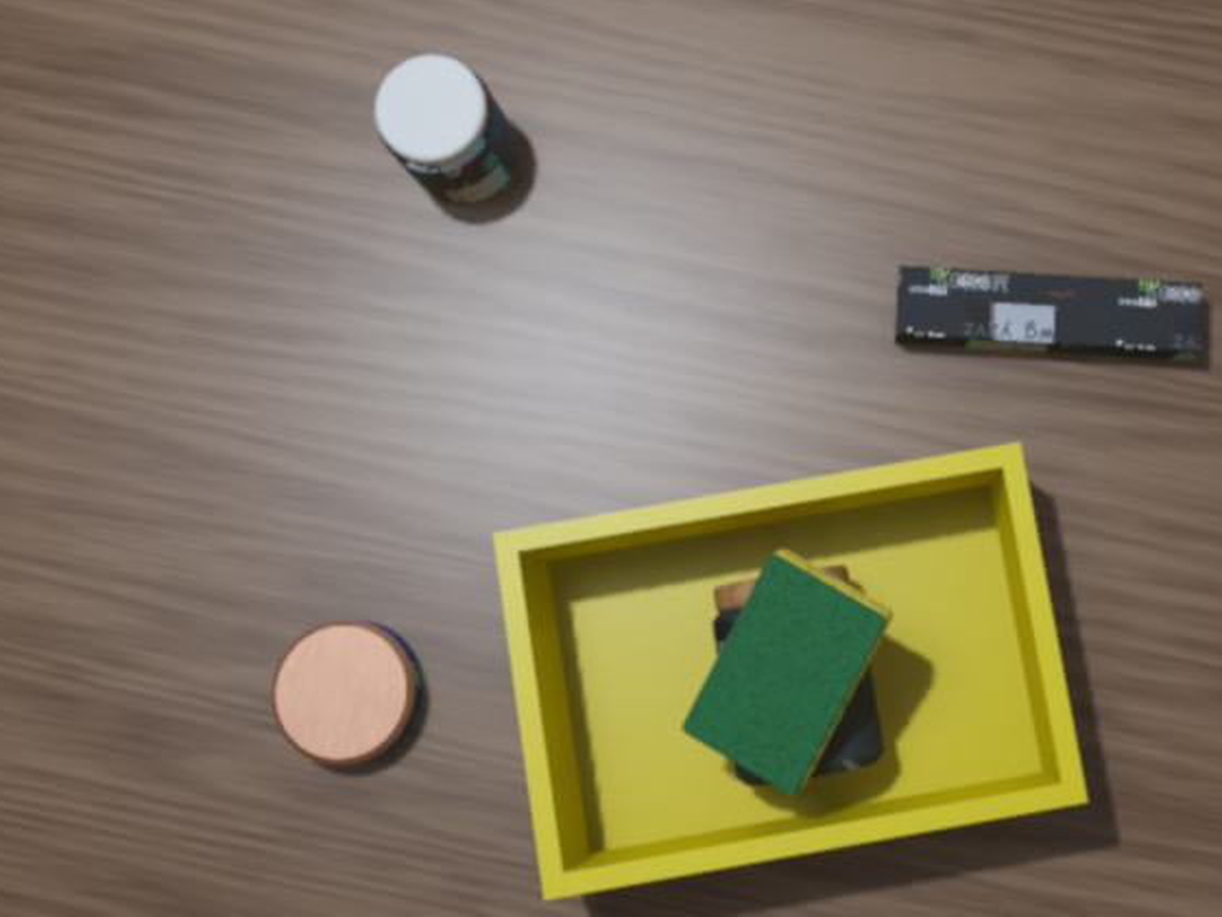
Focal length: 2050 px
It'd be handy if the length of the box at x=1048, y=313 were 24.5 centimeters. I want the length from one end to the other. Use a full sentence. Along its longest axis, the box at x=1048, y=313 measures 18.5 centimeters.
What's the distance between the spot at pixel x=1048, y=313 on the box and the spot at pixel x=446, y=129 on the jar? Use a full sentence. The distance from the spot at pixel x=1048, y=313 on the box to the spot at pixel x=446, y=129 on the jar is 37.7 centimeters.
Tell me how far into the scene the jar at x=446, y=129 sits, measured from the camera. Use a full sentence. Along the camera's viewing axis, the jar at x=446, y=129 is 119.4 centimeters out.
